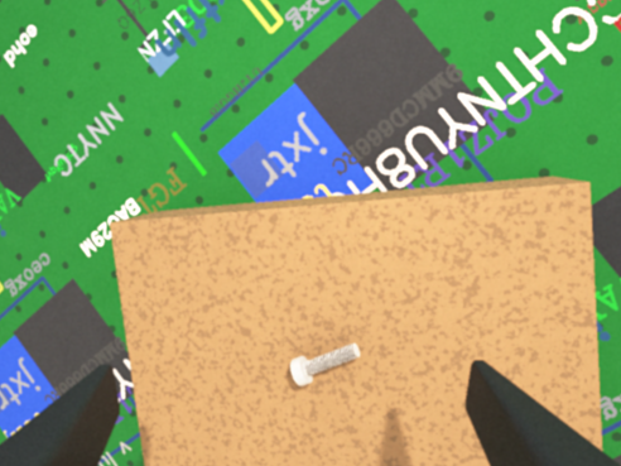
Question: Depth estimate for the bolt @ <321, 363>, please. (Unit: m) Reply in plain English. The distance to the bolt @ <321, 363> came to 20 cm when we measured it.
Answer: The answer is 0.2 metres.

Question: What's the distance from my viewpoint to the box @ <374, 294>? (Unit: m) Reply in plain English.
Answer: The depth is 0.199 metres.

